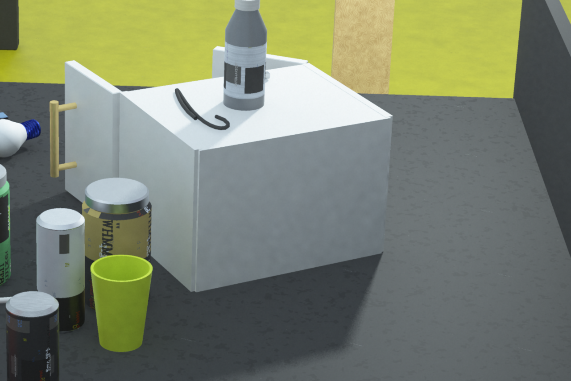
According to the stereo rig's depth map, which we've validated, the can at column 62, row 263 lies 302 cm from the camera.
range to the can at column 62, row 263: 302 cm.
